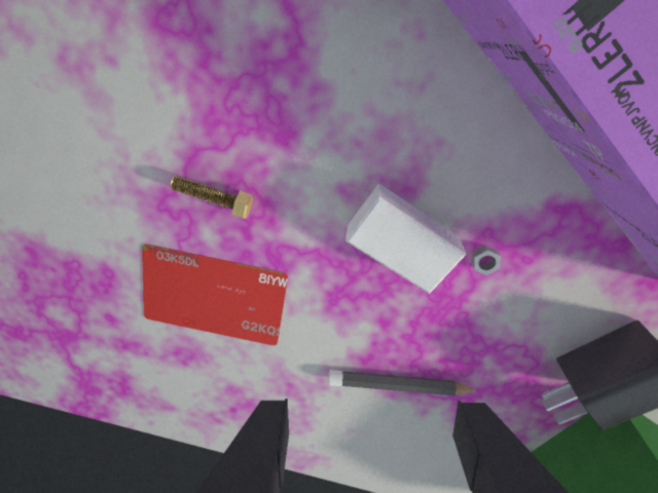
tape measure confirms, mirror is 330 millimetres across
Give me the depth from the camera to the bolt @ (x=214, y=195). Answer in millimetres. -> The distance between the lens and the bolt @ (x=214, y=195) is 214 millimetres.
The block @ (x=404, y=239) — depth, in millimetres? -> The z-distance from the camera to the block @ (x=404, y=239) is 199 millimetres.
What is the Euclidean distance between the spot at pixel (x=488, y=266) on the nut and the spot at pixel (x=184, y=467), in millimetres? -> Measured in 3D, the distance from the spot at pixel (x=488, y=266) on the nut to the spot at pixel (x=184, y=467) is 1921 millimetres.
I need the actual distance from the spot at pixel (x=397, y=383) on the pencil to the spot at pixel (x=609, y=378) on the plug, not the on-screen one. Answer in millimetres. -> The distance from the spot at pixel (x=397, y=383) on the pencil to the spot at pixel (x=609, y=378) on the plug is 111 millimetres.
